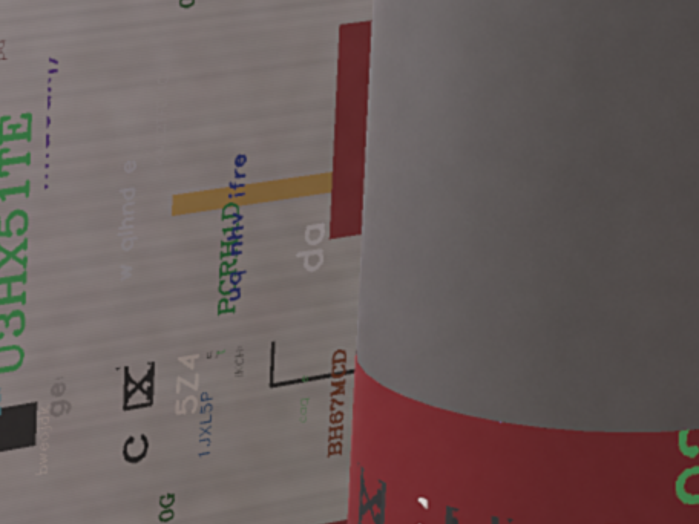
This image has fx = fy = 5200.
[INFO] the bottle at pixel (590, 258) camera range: 0.94 meters
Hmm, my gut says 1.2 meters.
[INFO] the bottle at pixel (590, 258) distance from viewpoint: 0.94 meters
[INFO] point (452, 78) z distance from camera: 0.95 meters
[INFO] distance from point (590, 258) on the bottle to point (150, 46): 0.22 meters
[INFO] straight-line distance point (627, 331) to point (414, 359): 0.04 meters
